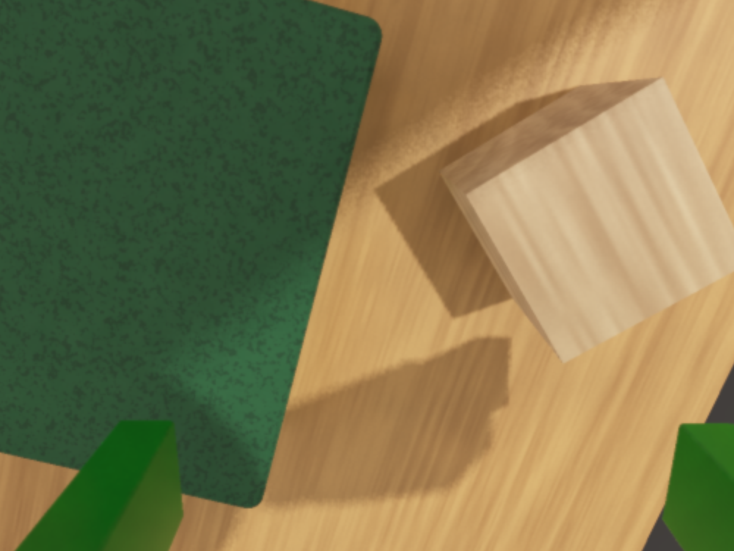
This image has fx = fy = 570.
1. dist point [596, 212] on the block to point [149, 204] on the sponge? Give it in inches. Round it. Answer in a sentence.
A string stretched from point [596, 212] on the block to point [149, 204] on the sponge would measure 3 inches.
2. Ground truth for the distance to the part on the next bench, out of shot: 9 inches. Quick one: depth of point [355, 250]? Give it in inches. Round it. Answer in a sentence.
In camera coordinates, point [355, 250] has a depth of 6 inches.
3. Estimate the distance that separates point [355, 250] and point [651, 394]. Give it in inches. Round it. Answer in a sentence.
The straight-line distance between point [355, 250] and point [651, 394] is 3 inches.
